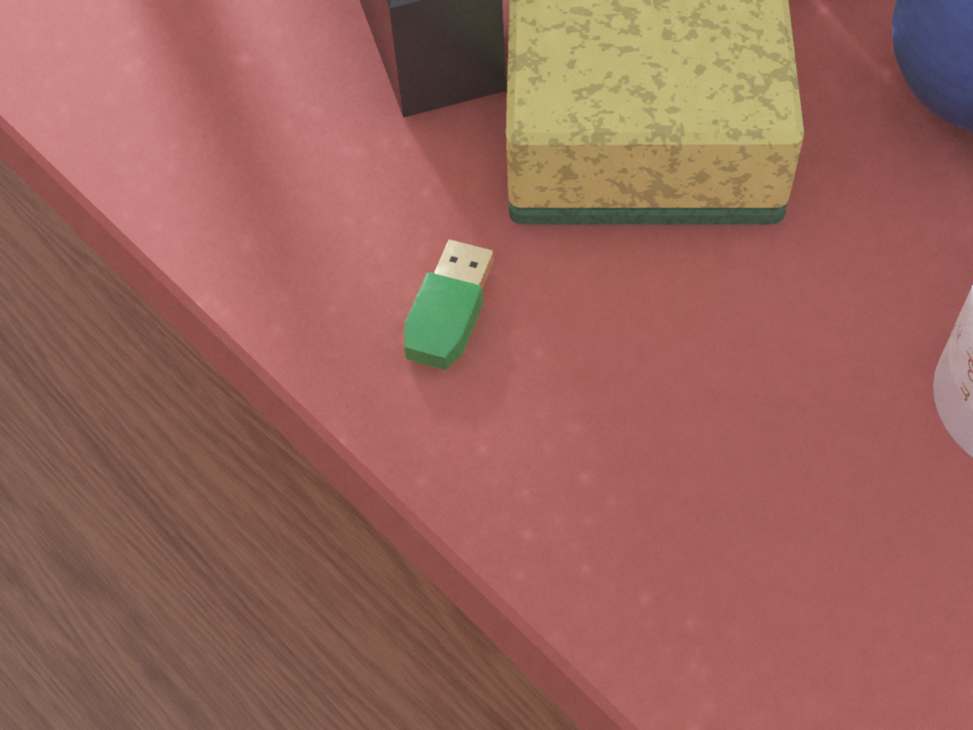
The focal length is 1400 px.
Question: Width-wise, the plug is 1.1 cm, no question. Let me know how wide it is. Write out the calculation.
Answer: Physical size = 1.1 cm (given)
No estimate is needed, so the answer is 1.1 cm.
